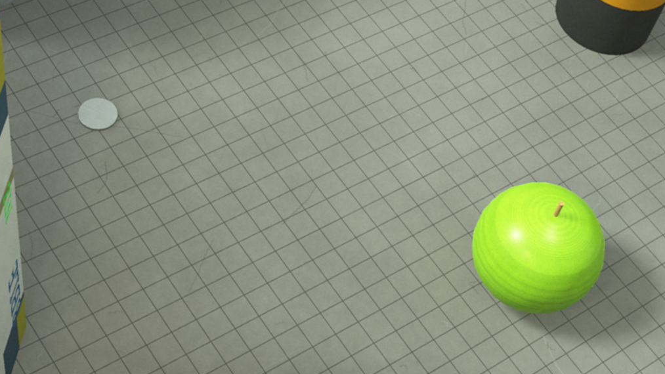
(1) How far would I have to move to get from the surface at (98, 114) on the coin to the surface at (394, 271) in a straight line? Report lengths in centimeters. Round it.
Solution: ~18cm
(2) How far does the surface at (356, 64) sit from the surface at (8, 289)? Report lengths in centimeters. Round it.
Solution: ~26cm
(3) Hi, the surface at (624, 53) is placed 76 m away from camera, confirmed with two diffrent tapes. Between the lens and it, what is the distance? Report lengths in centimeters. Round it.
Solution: It looks closer to 76cm, so I'd double-check that 76 m.
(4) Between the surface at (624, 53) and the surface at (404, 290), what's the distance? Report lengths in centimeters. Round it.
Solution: ~22cm
